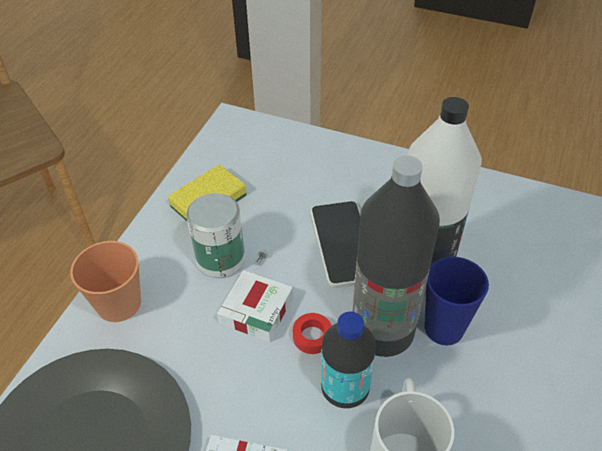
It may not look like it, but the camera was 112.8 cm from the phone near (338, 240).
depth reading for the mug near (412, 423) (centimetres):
87.5
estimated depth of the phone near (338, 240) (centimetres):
112.8
